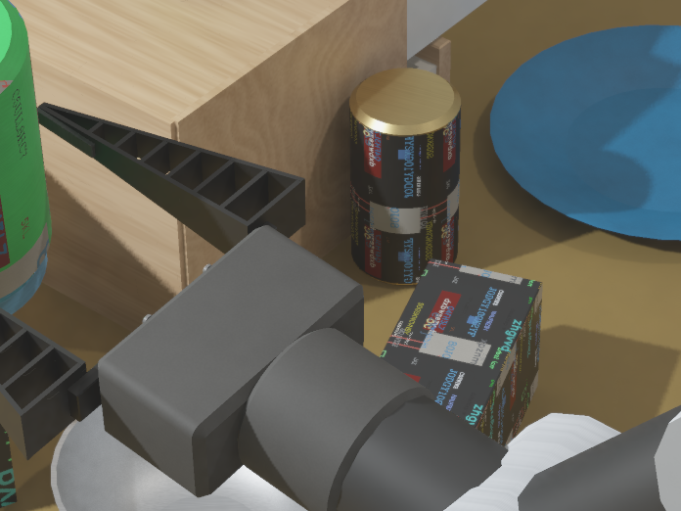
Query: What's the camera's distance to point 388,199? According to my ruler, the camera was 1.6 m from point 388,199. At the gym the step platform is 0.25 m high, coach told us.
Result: 1.6 m
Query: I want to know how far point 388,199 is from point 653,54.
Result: 0.31 m
